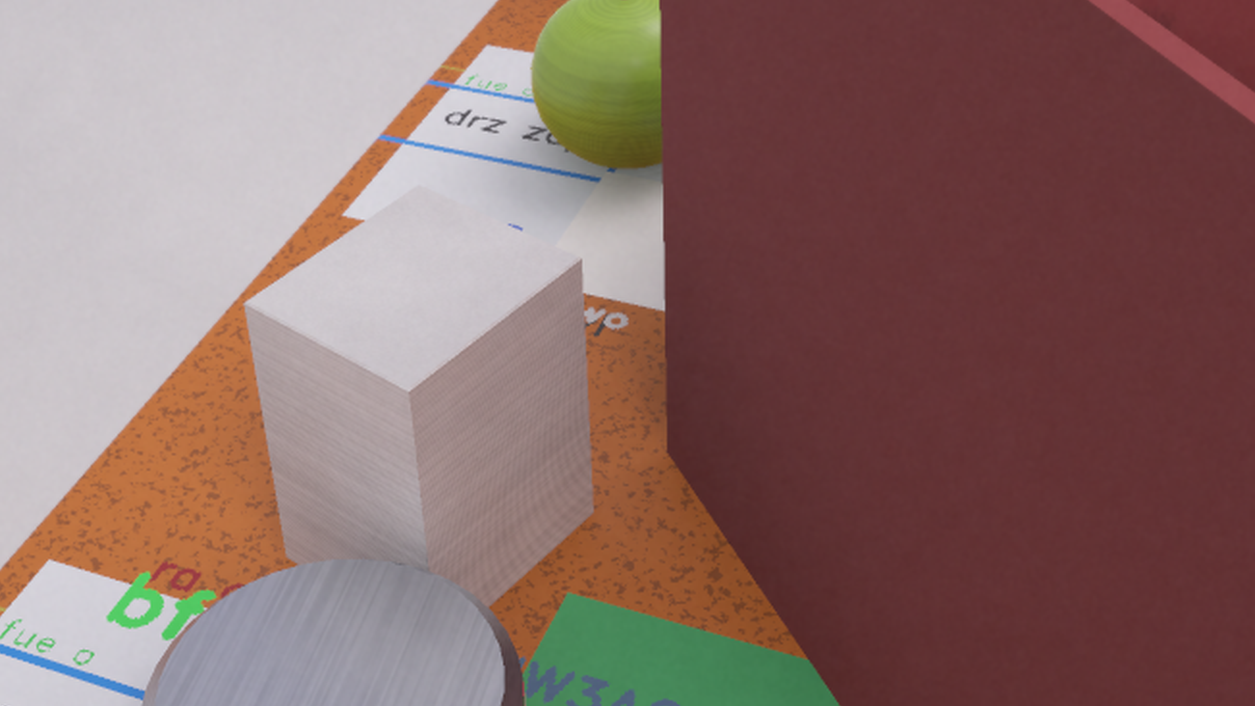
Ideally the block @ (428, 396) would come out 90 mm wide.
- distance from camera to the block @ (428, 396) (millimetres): 444
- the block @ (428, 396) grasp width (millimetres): 81
